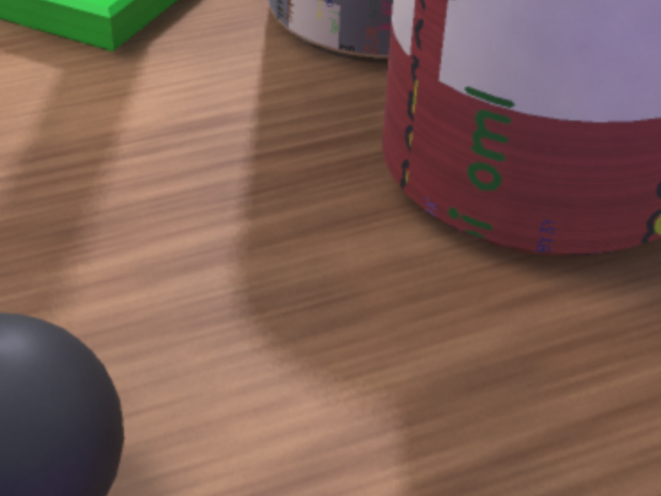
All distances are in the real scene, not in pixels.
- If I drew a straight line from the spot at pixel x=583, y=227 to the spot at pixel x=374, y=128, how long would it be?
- 7.4 cm.
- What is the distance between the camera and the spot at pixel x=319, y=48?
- 33.3 cm.
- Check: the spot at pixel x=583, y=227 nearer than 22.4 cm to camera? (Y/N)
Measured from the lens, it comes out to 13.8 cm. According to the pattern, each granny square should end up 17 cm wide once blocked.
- Y.
